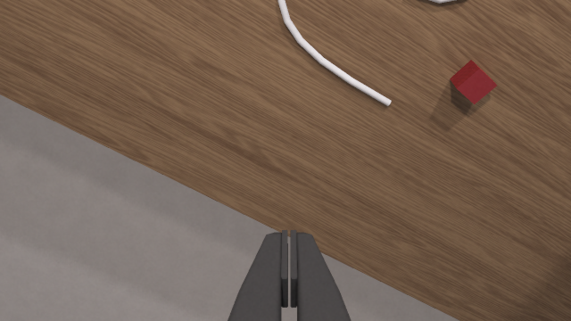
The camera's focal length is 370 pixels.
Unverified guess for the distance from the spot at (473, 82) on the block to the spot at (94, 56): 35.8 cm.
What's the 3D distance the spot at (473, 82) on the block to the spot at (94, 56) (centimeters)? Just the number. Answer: 38.7
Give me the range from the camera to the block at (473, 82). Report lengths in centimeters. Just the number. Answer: 34.8
